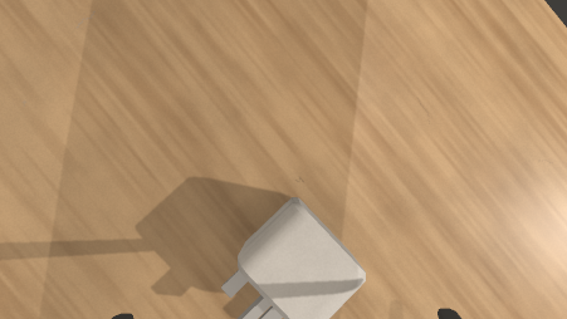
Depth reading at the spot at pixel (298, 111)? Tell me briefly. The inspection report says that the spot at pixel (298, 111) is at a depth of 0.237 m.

Based on your figure, 0.237 m.

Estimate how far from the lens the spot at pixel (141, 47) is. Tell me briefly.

Depth: 0.239 m.

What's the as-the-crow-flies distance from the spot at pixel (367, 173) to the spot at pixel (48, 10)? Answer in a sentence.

I get 0.231 m.

